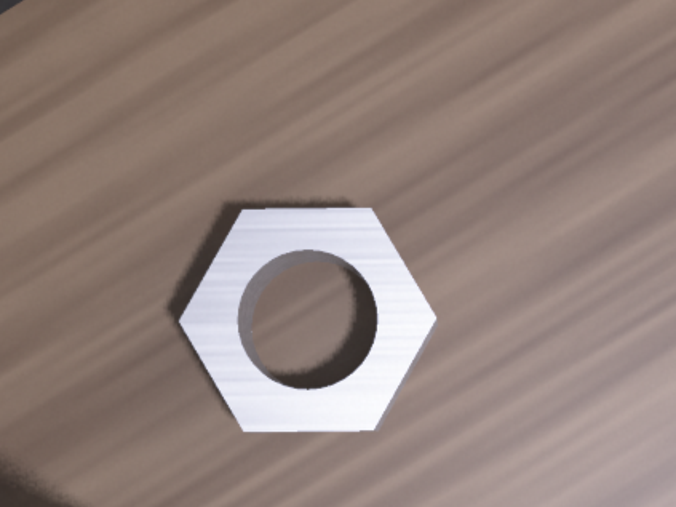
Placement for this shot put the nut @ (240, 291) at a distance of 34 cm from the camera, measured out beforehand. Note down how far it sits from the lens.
34 cm from the camera.
